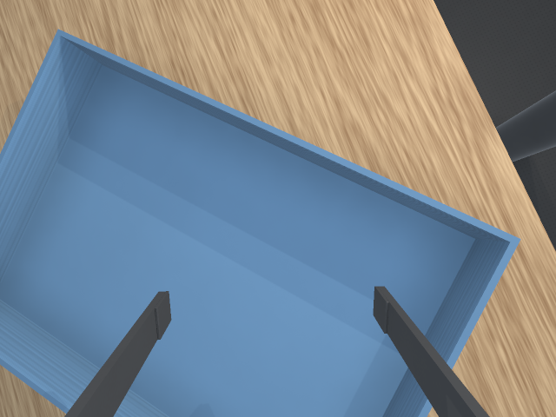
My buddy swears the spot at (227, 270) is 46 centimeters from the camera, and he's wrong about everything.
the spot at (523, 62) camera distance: 76 centimeters
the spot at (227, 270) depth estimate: 23.3 centimeters
